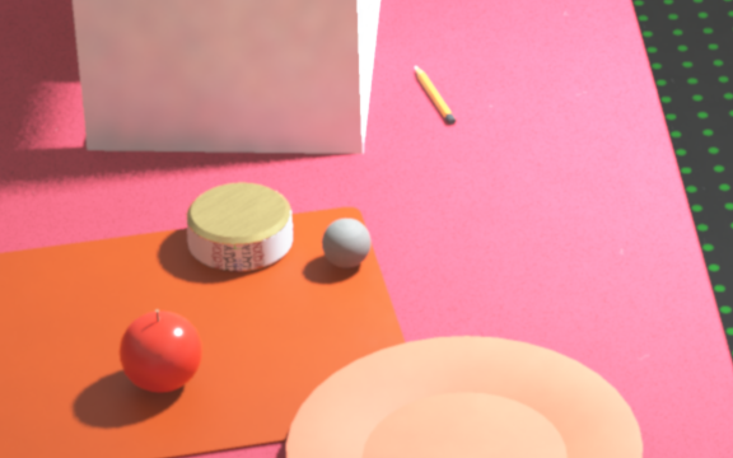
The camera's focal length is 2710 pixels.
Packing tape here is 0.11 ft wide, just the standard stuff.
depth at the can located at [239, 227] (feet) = 7
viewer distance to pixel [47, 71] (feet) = 8
